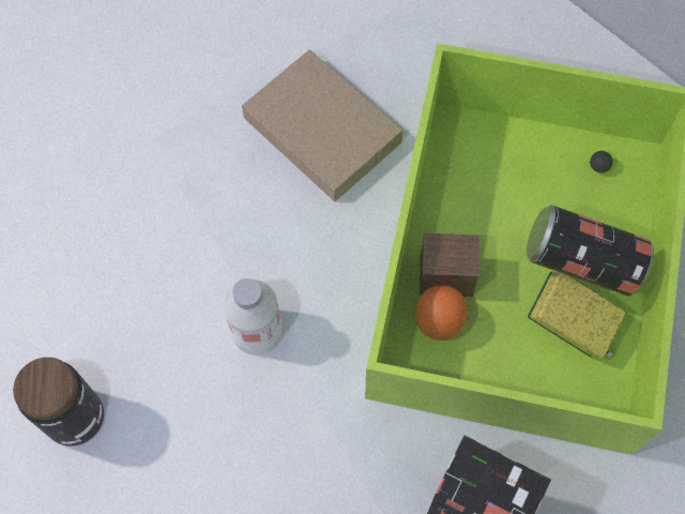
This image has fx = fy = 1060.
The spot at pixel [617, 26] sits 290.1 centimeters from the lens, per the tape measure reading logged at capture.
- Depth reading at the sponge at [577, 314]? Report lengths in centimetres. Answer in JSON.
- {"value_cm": 159}
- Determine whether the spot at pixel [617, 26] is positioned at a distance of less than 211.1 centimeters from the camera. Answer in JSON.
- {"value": false}
